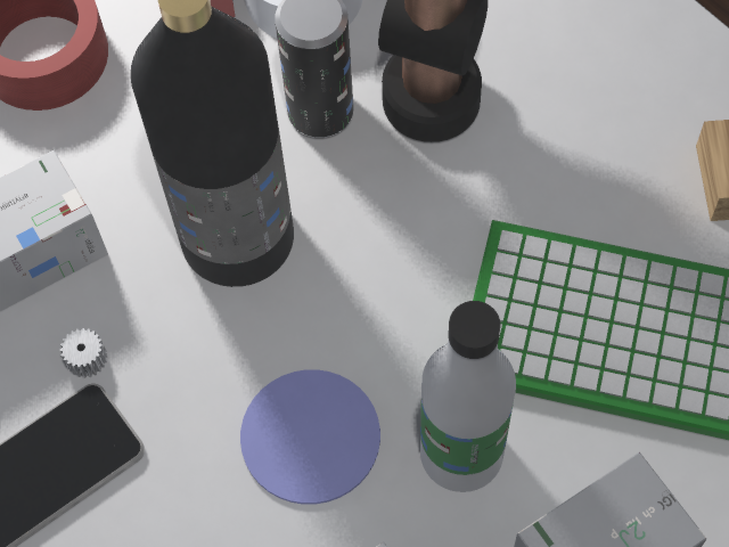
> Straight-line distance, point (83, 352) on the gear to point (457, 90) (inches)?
13.7 inches.
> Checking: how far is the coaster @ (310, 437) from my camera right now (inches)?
42.8 inches.
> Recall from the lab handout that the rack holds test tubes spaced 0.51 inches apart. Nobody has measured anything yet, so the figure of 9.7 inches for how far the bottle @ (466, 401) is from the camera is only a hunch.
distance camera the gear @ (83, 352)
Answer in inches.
43.3 inches.
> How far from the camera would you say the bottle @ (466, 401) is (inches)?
36.6 inches.
